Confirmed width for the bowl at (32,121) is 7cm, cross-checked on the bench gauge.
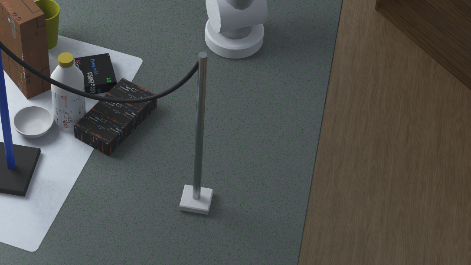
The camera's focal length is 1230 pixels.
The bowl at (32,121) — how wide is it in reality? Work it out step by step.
Physical span ≈ 7.0 cm (given)
No estimate is needed, so the answer is 7.0 cm.
